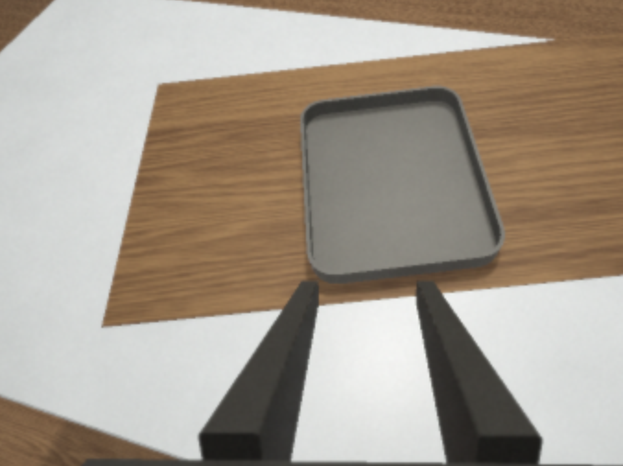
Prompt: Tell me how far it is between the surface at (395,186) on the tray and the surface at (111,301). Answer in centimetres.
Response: 30.3 centimetres

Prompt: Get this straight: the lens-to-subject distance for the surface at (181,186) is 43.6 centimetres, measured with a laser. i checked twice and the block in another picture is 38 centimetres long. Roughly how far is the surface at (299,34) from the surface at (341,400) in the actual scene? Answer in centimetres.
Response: 45.6 centimetres

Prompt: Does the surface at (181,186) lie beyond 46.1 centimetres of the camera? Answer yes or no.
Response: no

